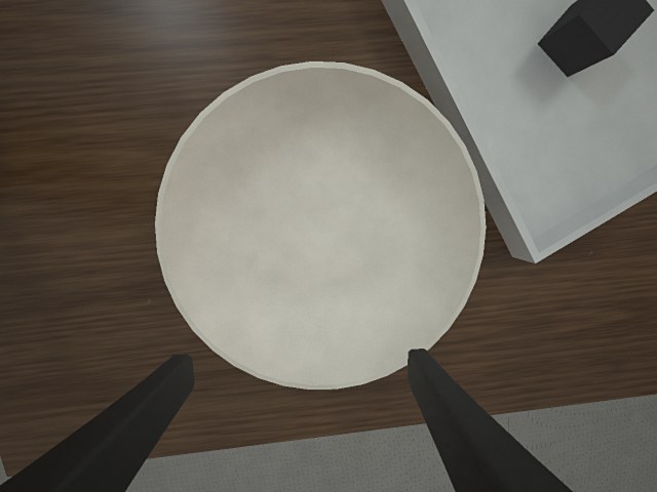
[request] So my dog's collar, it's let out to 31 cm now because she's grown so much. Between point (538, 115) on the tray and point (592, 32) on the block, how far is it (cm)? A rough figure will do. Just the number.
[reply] 5
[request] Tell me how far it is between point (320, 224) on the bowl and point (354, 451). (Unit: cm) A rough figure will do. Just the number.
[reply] 124
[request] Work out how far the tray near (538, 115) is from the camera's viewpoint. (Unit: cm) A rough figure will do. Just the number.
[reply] 20
